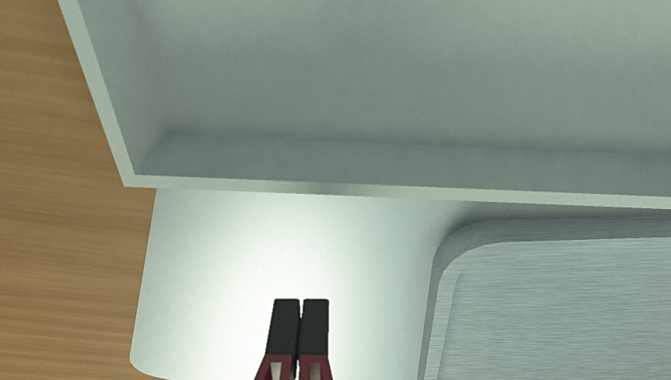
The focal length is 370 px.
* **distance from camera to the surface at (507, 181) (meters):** 0.12
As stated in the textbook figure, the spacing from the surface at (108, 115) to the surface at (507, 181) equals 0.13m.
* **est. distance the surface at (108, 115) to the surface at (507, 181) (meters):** 0.13
